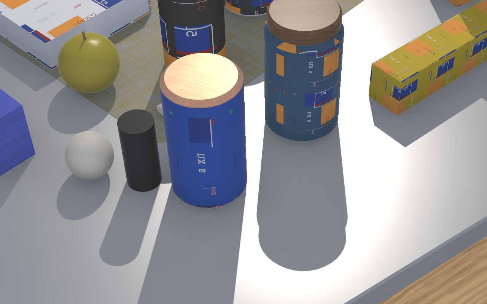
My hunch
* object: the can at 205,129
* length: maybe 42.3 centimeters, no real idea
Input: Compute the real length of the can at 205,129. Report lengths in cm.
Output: 13.2 cm
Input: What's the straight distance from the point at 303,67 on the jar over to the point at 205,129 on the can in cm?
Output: 11.2 cm
